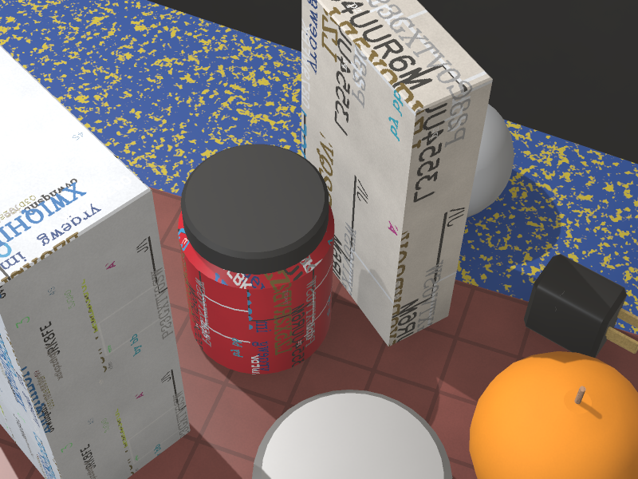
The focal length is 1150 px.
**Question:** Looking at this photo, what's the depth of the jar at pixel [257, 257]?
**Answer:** Roughly 0.477 m.

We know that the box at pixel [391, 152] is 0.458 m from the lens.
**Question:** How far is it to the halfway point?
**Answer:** That would be 0.229 m.

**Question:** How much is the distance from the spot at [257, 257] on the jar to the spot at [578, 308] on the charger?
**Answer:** 0.157 m

